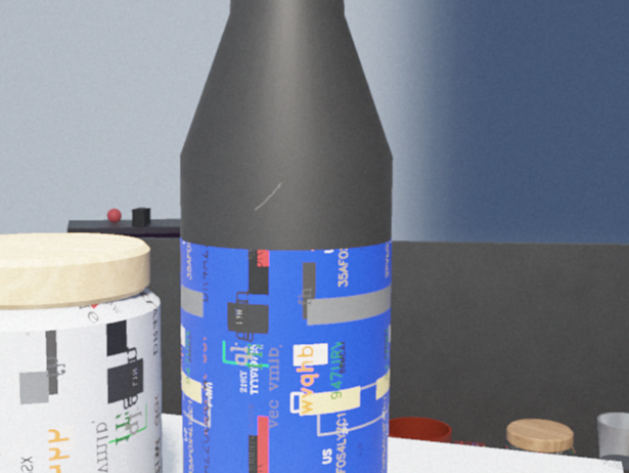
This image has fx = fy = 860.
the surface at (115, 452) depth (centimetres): 26.3
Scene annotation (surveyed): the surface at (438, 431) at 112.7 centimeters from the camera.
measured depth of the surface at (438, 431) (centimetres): 112.7
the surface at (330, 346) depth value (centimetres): 22.2
